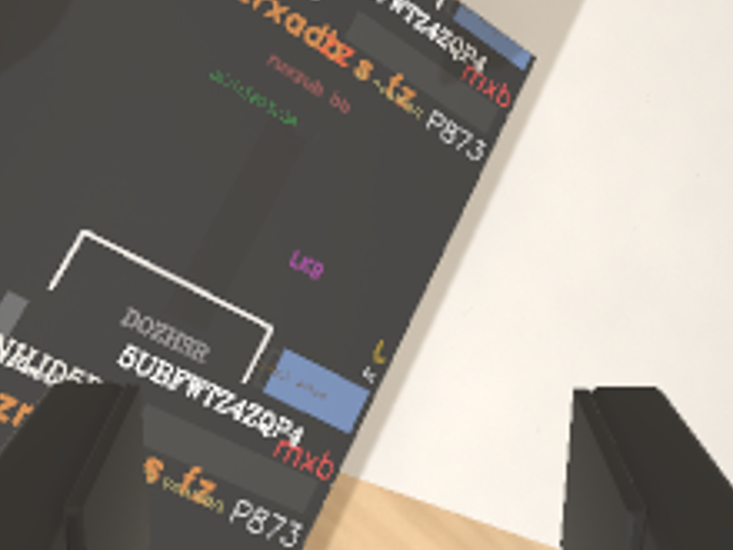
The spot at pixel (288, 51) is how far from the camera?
0.175 meters
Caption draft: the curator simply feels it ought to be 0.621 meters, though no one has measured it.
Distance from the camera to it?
0.175 meters
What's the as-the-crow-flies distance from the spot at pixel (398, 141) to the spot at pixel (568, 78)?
0.081 meters
